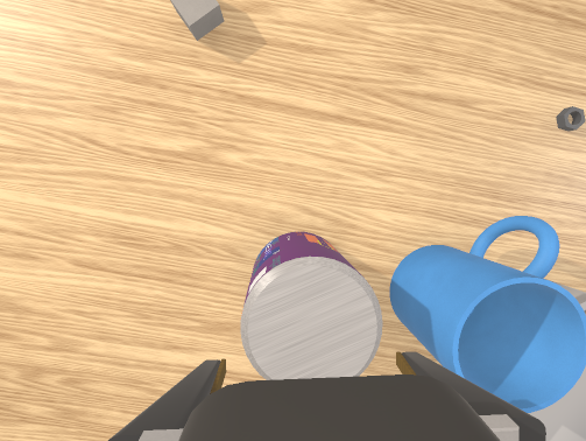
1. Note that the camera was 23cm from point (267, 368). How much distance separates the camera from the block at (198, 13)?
31cm
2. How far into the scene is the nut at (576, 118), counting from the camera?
36cm
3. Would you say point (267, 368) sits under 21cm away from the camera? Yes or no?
no
